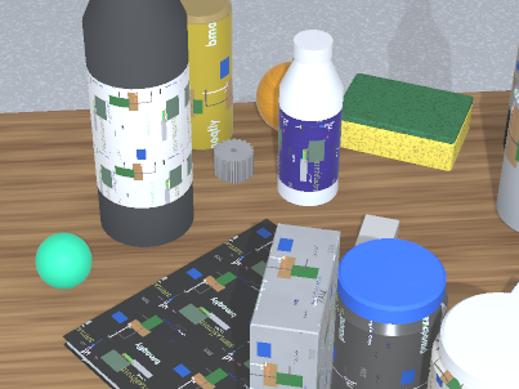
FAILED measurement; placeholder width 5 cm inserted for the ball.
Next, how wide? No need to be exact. about 4 cm
